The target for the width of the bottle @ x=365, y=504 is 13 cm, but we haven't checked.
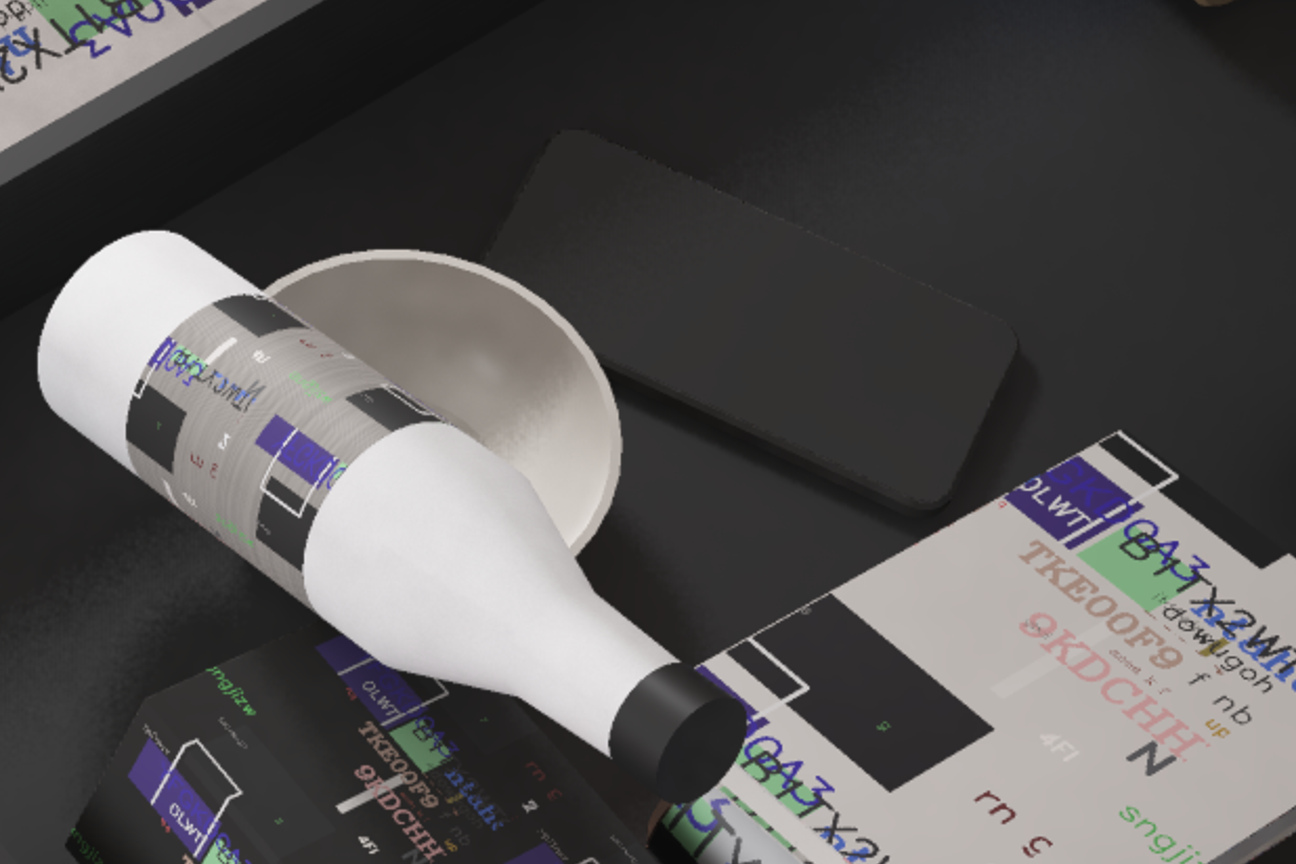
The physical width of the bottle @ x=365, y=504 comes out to 6 cm.
